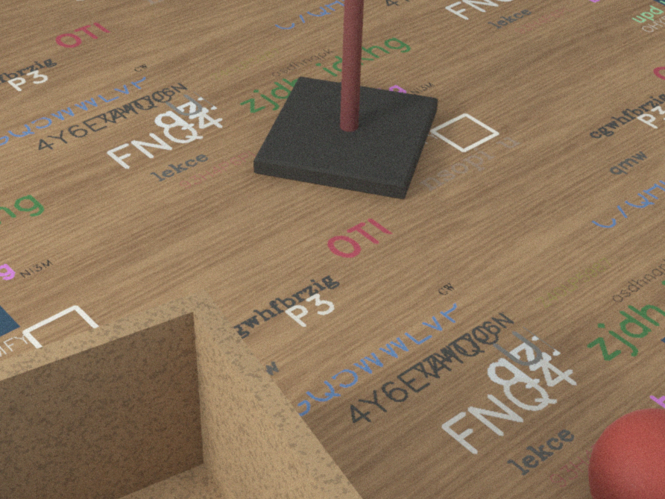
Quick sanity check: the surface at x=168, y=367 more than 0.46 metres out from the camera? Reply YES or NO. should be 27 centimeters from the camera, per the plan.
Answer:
YES
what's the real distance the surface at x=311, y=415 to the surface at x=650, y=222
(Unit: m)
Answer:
0.308
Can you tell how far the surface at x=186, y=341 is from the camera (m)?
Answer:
0.624
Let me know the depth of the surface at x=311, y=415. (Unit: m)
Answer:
0.724
